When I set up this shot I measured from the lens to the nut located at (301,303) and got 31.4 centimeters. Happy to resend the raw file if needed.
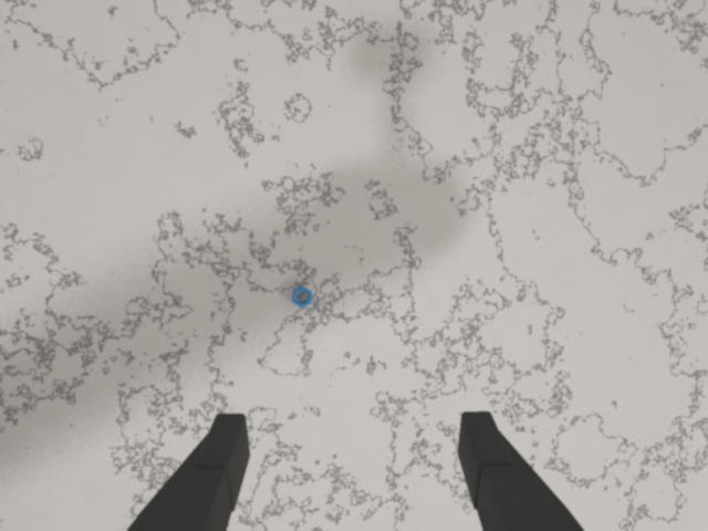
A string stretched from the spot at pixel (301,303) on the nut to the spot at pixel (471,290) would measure 13.8 centimeters.
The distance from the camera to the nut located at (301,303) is 31.4 centimeters.
